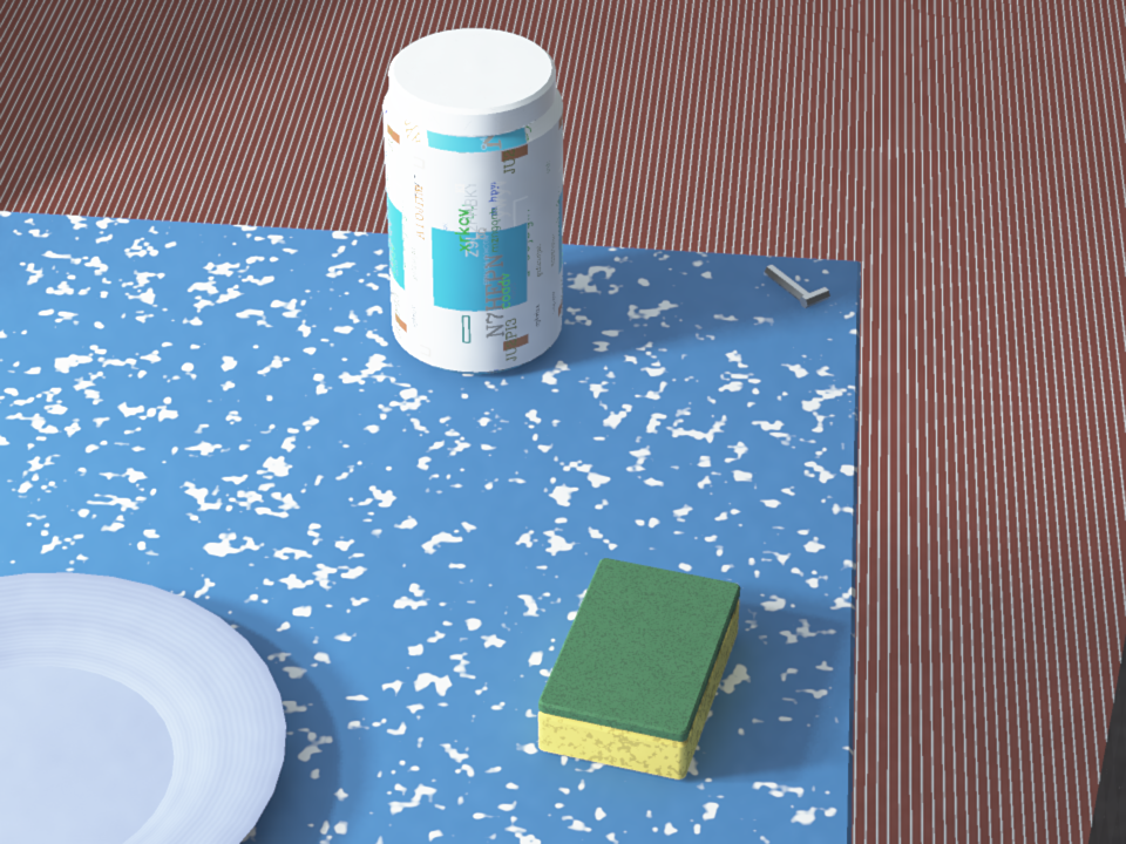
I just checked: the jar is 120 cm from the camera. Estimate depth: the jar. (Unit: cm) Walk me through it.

Depth ~ 120.0 cm, as given
No estimate is needed, so the answer is 120.0 cm.
